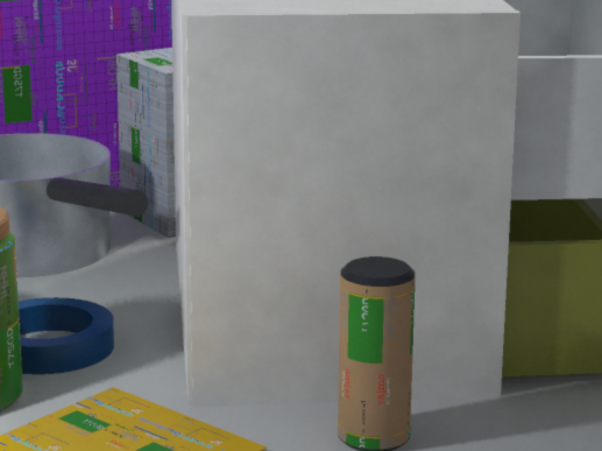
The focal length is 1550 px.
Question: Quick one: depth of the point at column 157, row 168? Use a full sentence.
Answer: The range from the camera to the point at column 157, row 168 is 156.4 cm.

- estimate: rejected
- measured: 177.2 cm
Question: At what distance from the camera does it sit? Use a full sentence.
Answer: Along the camera's viewing axis, the point at column 157, row 168 is 177.2 cm out.

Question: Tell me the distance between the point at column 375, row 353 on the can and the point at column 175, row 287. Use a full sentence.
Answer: Measured in 3D, the distance from the point at column 375, row 353 on the can to the point at column 175, row 287 is 43.9 cm.

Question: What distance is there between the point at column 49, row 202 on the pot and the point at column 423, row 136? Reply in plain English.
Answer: Straight-line distance, the point at column 49, row 202 on the pot to the point at column 423, row 136: 50.2 cm.

